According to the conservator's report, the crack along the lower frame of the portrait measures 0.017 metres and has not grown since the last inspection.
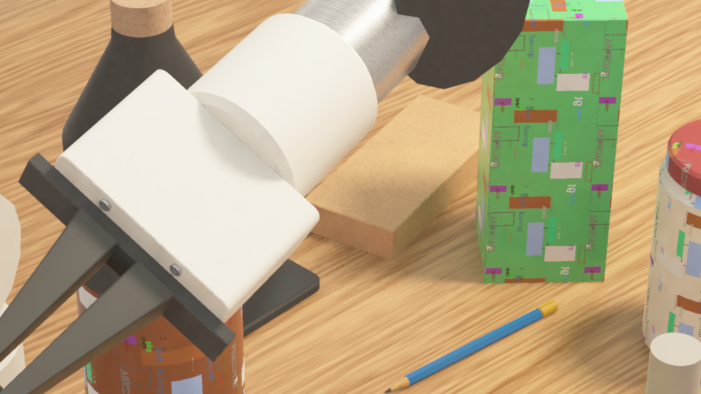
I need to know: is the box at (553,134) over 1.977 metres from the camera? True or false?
false
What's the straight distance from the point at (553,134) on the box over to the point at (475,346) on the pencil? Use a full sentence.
Measured in 3D, the distance from the point at (553,134) on the box to the point at (475,346) on the pencil is 0.139 metres.
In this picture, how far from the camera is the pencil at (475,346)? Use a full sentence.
The camera is separated from the pencil at (475,346) by 1.229 metres.
